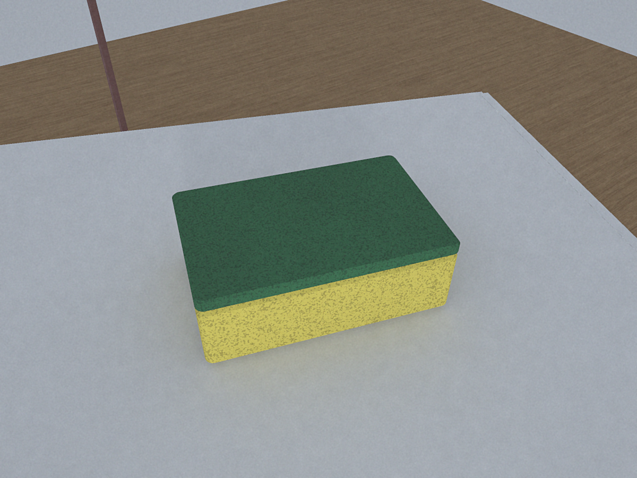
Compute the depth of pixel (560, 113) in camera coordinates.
143.5 inches
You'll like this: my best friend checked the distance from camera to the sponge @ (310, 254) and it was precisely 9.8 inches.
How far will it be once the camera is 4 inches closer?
5.8 inches
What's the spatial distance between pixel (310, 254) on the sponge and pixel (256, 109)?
153.1 inches
